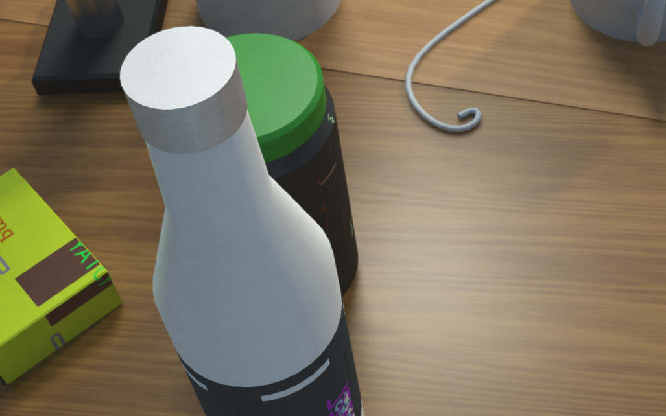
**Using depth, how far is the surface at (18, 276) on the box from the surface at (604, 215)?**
roughly 28.2 centimetres

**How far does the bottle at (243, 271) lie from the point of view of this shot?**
Depth: 30.7 centimetres.

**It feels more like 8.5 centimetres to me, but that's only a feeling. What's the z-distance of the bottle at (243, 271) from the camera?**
I'd estimate 30.7 centimetres.

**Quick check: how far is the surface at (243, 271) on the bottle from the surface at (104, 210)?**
Roughly 25.6 centimetres.

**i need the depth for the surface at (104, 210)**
That's 54.5 centimetres.

